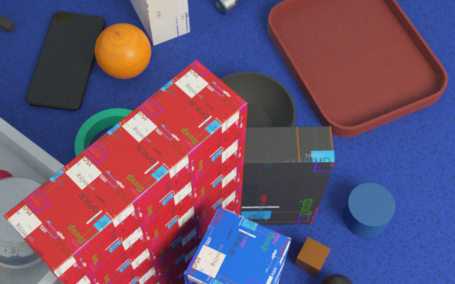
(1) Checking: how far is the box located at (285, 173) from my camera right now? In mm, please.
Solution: 627 mm
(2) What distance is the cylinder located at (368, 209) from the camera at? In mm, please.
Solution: 726 mm
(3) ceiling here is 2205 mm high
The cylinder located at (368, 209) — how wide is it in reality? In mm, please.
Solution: 52 mm
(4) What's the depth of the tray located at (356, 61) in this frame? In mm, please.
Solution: 862 mm
